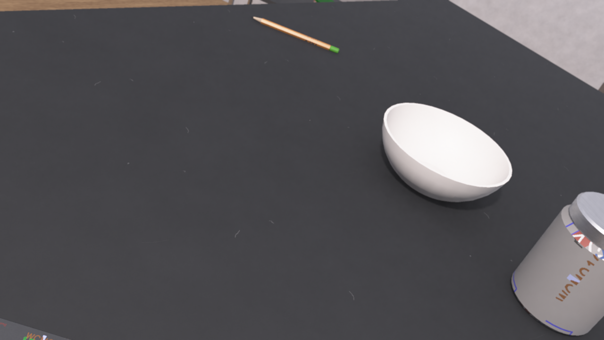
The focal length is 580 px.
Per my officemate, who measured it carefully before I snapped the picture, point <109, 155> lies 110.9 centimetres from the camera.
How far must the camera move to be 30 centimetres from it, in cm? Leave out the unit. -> 80.9
